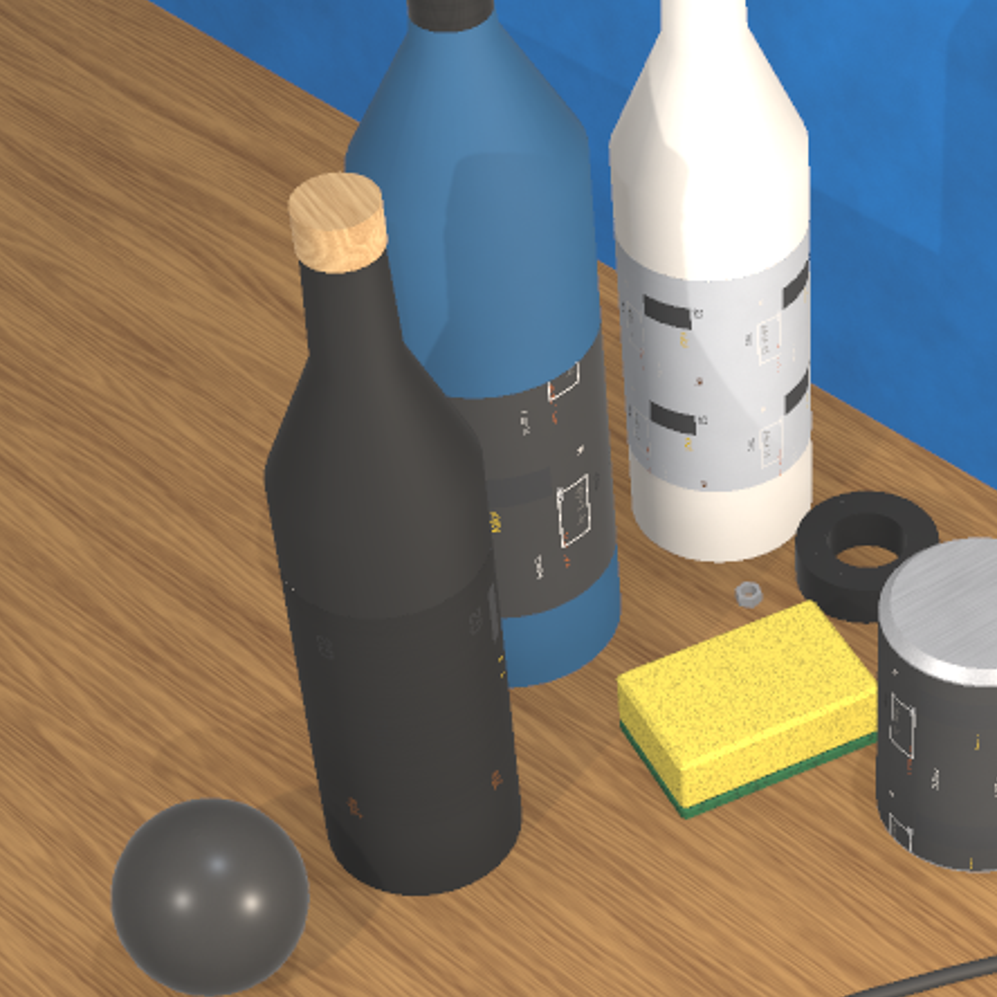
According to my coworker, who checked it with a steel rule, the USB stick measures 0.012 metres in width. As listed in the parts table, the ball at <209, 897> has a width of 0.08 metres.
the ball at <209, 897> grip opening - 0.08 metres
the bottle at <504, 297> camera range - 1.25 metres
